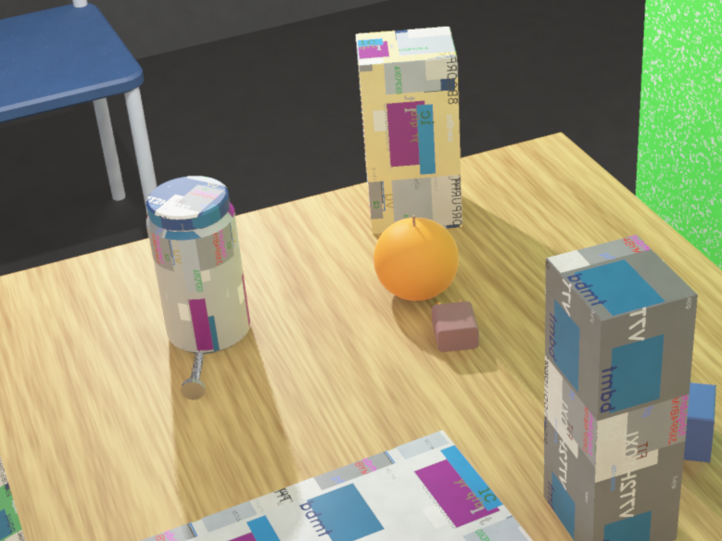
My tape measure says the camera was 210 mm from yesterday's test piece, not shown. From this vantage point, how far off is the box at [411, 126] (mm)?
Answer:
1211 mm.
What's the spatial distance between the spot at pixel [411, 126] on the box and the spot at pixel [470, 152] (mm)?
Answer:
1845 mm.
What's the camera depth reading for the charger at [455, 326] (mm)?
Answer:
1104 mm.
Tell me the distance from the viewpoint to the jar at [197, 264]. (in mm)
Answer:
1077 mm.
